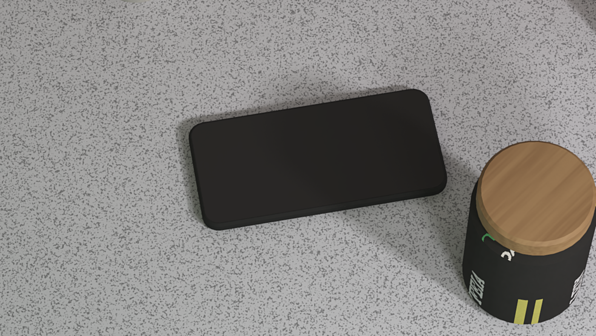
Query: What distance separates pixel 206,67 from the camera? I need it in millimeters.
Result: approx. 1340 mm
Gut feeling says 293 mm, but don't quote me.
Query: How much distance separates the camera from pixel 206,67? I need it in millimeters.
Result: approx. 1340 mm
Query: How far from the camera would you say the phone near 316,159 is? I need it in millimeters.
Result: approx. 1300 mm
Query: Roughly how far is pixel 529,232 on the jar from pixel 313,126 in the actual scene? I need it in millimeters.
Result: approx. 193 mm
